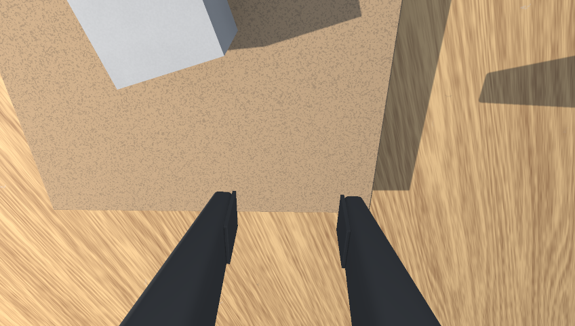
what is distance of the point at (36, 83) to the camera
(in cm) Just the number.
20
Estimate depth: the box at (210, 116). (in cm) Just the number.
21
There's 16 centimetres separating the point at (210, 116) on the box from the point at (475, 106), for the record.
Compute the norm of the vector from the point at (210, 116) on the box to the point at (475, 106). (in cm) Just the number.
16
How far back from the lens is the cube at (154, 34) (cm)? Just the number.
13.8
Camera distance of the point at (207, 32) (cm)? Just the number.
13.7
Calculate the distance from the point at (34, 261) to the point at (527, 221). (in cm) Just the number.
38.1
